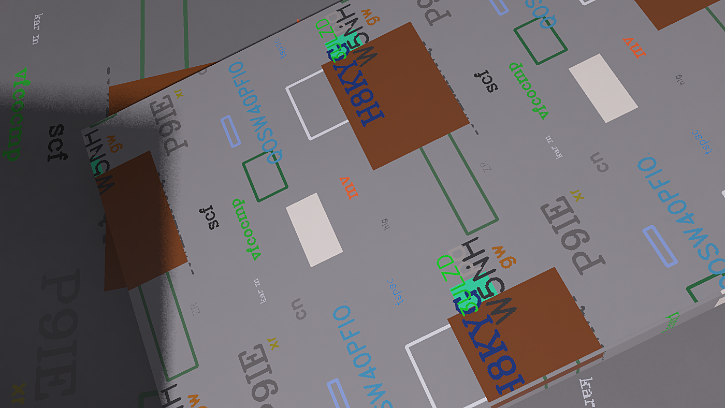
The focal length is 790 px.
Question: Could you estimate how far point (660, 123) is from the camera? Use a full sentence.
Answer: The distance from the camera to point (660, 123) is 10 inches.

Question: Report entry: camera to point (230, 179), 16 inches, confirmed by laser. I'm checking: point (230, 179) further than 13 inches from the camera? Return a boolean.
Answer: true

